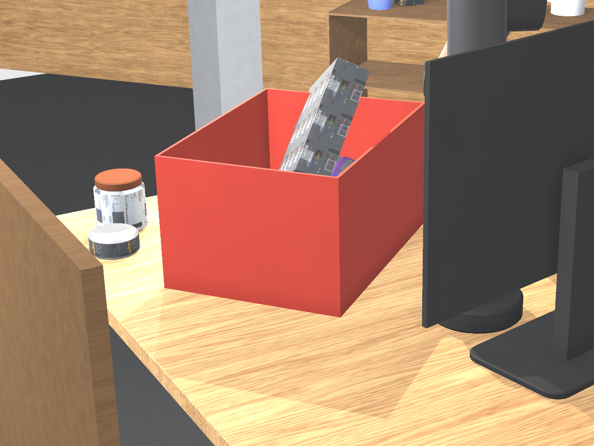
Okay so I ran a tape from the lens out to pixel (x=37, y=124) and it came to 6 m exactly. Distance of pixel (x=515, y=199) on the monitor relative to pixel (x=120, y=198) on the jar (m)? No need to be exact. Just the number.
0.9
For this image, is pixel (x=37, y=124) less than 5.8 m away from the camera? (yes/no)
No
